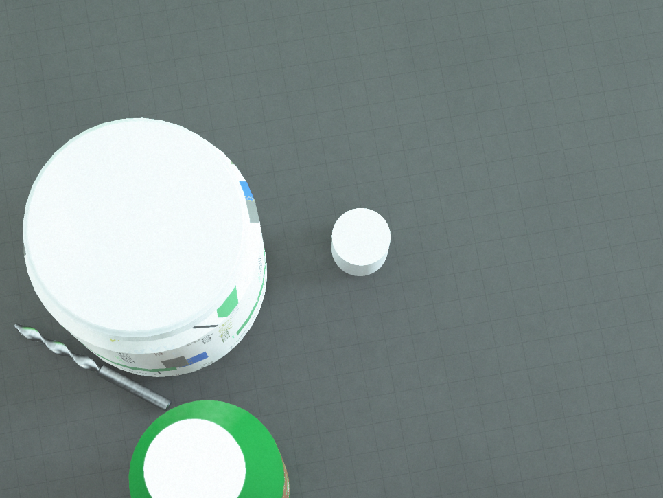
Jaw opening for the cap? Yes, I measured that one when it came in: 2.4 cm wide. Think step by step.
Actual span = 2.4 cm (as stated)
So the width is 2.4 cm.
